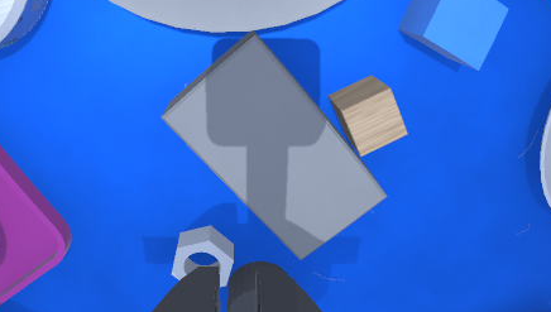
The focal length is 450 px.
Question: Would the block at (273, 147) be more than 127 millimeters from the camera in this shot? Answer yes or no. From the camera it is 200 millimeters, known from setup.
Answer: yes

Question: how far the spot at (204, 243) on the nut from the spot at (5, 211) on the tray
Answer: roughly 123 millimeters

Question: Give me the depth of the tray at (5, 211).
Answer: roughly 231 millimeters

